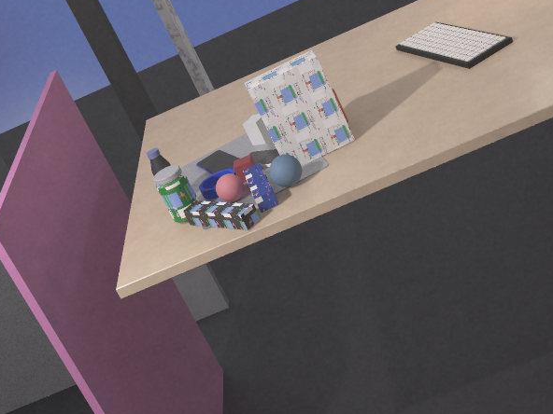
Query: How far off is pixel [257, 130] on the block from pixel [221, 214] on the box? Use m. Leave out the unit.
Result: 0.41
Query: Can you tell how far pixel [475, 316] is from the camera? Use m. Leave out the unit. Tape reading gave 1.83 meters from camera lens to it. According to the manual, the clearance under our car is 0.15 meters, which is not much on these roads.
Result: 1.83
